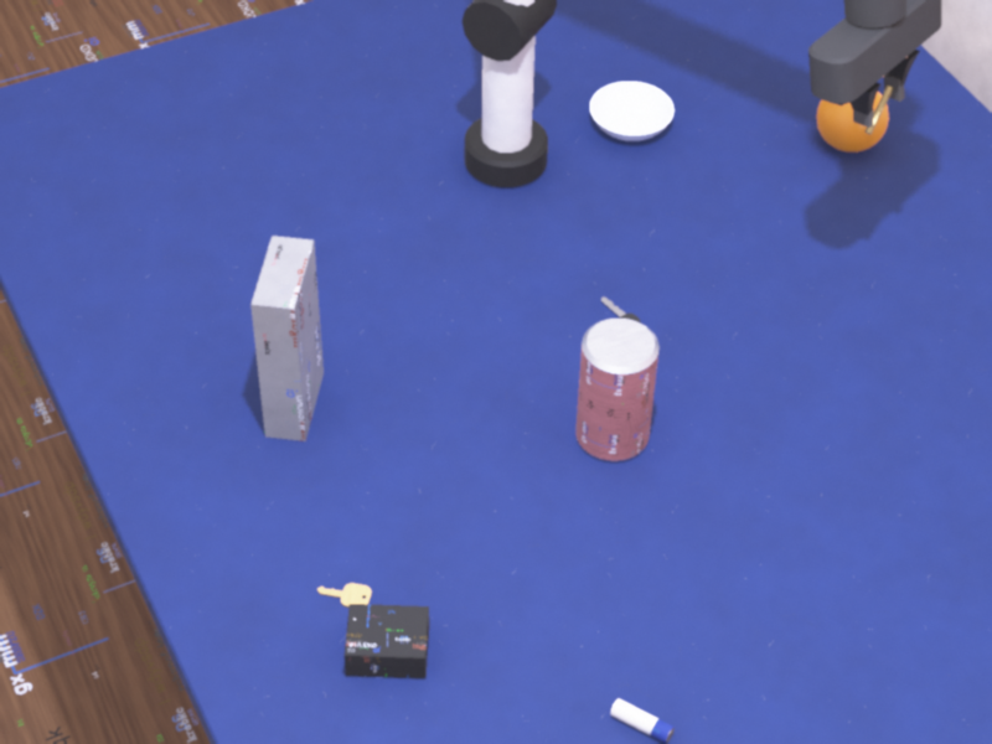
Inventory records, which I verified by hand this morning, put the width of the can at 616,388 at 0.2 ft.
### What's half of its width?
0.1 ft

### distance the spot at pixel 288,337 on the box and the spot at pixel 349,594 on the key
roughly 0.7 ft

